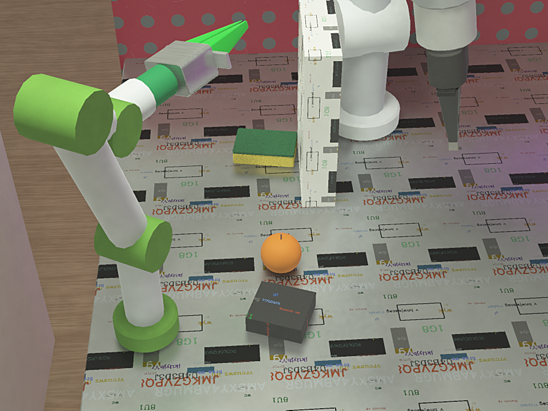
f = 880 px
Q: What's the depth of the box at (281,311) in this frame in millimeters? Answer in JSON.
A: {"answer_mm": 1215}
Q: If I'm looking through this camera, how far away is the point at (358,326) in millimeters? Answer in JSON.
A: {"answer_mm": 1232}
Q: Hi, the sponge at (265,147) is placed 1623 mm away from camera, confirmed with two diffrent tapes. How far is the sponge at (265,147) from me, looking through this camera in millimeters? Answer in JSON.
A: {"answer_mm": 1623}
